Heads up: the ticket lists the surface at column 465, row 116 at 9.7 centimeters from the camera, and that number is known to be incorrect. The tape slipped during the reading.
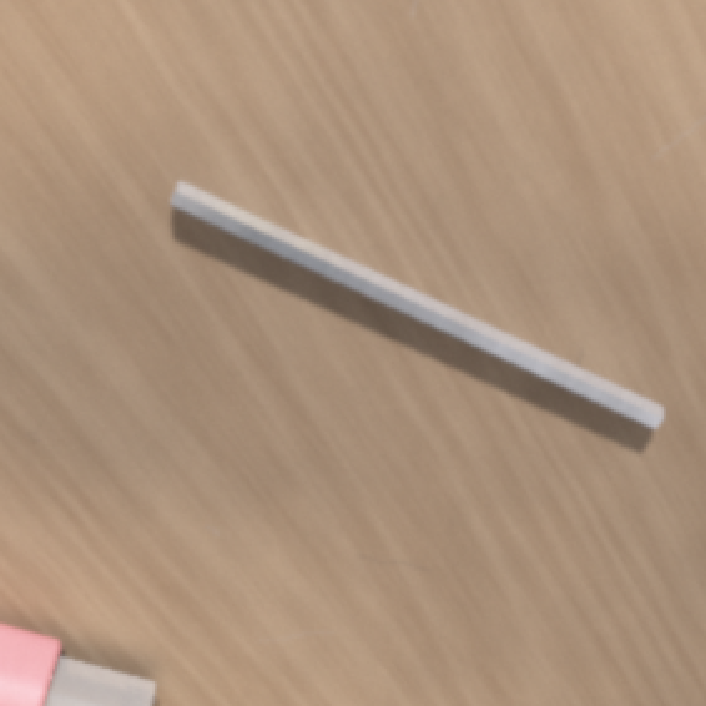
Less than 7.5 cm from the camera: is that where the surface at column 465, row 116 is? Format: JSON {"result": false}
